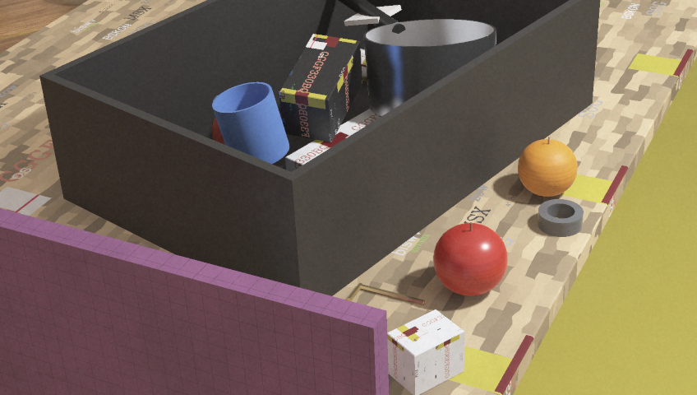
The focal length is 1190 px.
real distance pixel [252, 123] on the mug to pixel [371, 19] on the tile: 0.3 metres
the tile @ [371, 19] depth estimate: 1.6 metres
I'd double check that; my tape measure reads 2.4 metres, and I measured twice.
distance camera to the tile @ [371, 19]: 2.4 metres
